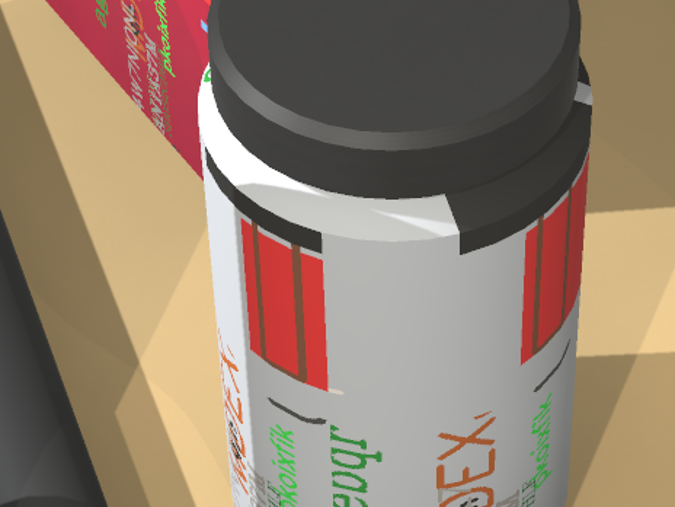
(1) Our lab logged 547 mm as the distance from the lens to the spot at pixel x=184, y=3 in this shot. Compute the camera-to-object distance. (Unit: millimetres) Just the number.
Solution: 547
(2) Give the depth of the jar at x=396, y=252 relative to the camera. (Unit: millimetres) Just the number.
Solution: 422
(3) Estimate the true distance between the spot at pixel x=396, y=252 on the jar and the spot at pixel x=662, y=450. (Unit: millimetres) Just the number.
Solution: 127
